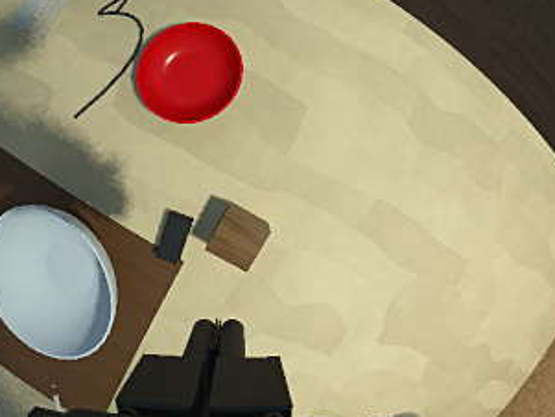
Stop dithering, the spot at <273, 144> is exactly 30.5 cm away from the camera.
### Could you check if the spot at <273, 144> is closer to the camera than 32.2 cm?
yes

